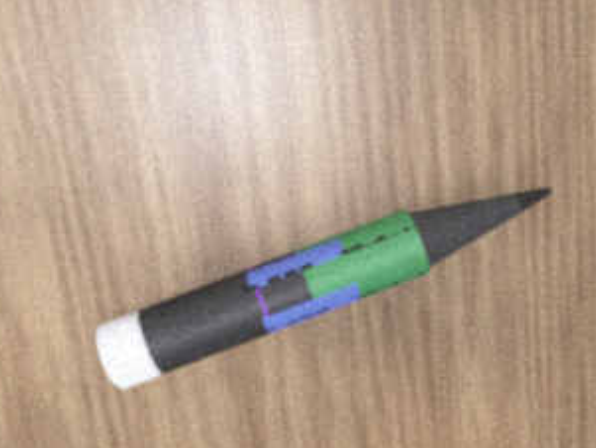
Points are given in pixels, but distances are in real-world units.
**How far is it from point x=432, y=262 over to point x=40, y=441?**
My estimate is 4.4 inches.

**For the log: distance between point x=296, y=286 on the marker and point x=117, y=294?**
Somewhere around 1.9 inches.

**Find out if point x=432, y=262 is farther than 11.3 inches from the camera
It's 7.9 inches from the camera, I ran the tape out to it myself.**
No.

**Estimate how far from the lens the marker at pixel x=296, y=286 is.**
It's 7.7 inches away.

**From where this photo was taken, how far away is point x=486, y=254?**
That's 8.5 inches.

